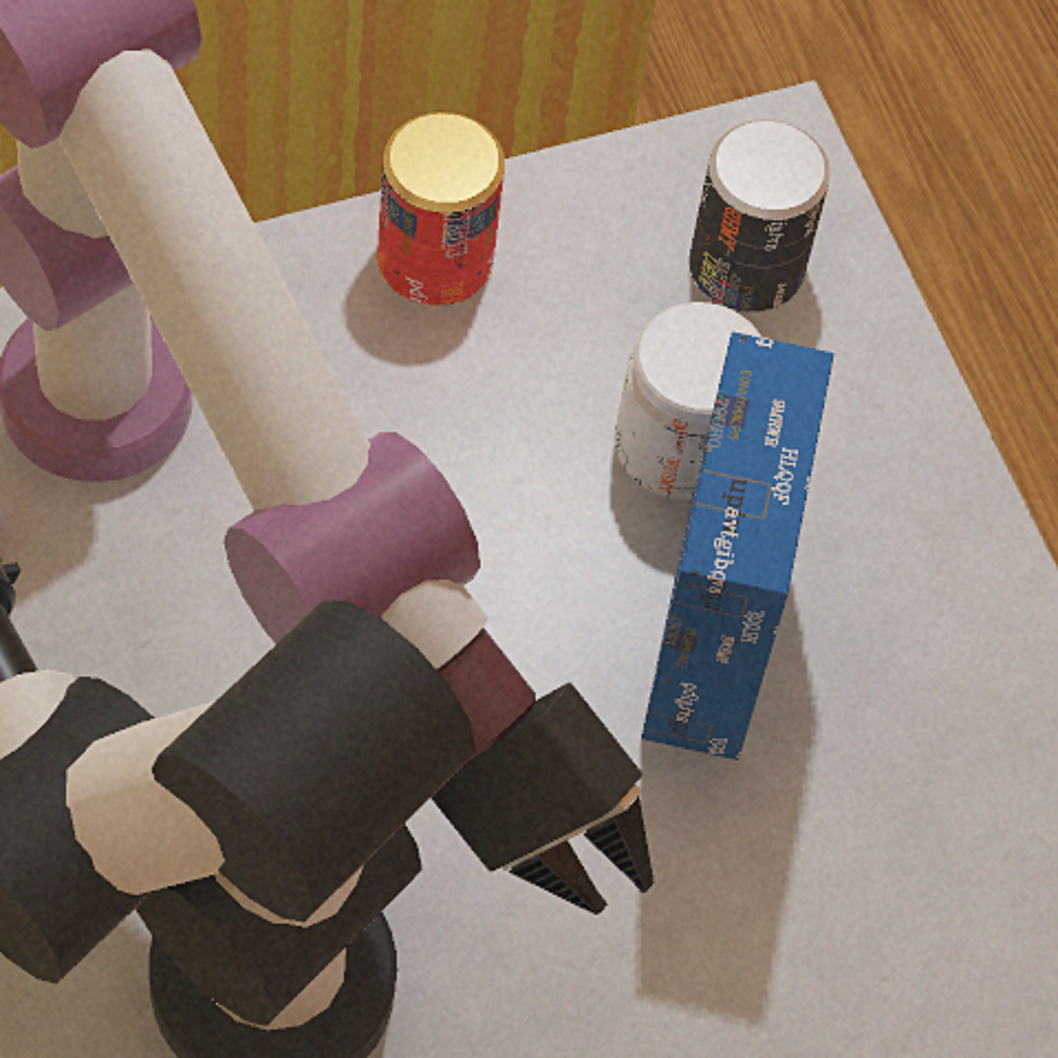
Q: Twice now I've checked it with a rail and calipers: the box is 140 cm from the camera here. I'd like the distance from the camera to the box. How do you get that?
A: Distance from the camera ≈ 140.0 cm (from the question)
Answer: 140.0 cm
